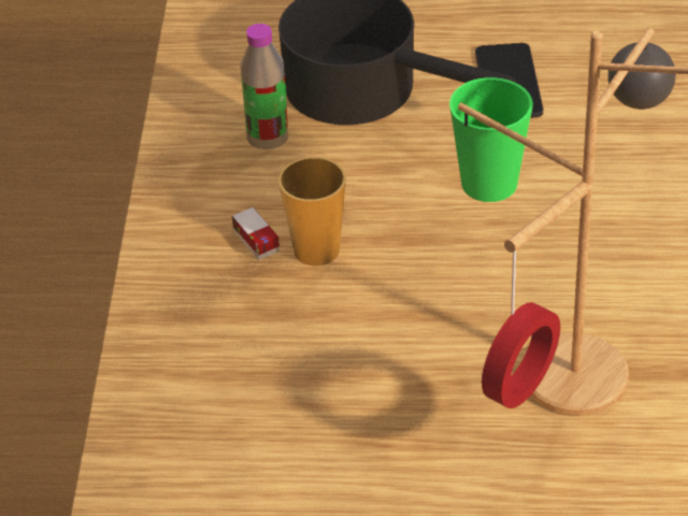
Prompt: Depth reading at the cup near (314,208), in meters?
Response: Roughly 2.2 m.

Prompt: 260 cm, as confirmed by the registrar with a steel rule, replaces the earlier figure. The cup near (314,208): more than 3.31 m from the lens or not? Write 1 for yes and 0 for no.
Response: 0

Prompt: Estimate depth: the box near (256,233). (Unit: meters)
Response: Roughly 2.7 m.

